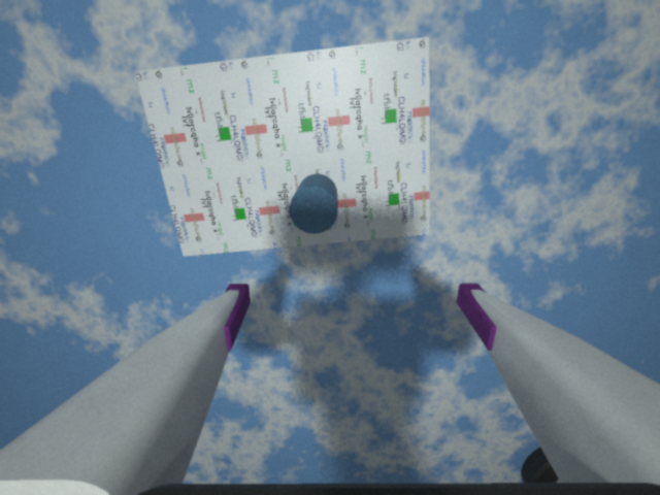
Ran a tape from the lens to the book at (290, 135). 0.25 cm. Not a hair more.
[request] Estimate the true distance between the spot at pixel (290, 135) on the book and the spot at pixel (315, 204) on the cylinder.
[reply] 6.8 cm
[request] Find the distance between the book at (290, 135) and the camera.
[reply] I think there's been a mix-up: it looks like 24.7 cm, not 0.25 cm.
